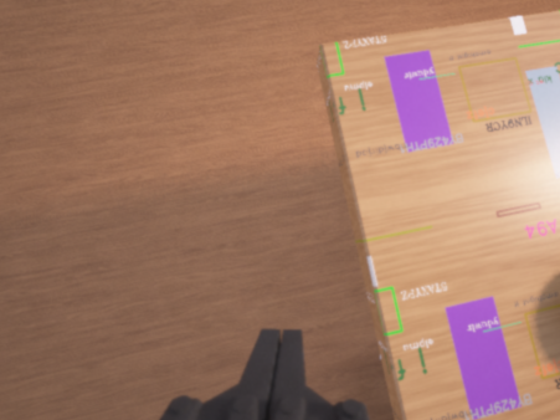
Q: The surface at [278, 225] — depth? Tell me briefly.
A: The surface at [278, 225] is at a depth of 99.8 cm.
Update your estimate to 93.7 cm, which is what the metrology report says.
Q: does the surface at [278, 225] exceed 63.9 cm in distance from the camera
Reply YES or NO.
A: YES
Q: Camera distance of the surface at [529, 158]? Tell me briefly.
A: The z-distance from the camera to the surface at [529, 158] is 21.6 cm.
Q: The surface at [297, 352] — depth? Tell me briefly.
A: The range from the camera to the surface at [297, 352] is 9 cm.
